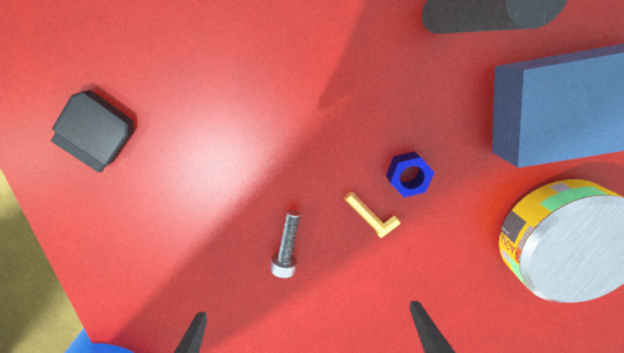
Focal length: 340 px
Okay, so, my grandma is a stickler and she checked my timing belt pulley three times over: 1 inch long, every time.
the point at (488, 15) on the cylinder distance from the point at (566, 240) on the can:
6.6 inches
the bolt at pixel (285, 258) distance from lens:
9.6 inches
